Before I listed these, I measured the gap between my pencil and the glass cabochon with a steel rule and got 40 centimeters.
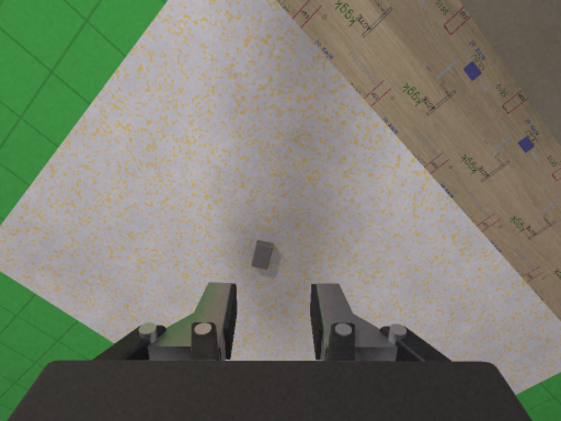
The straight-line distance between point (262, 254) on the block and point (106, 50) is 23 centimeters.
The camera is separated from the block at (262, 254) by 39 centimeters.
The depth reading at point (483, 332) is 44 centimeters.
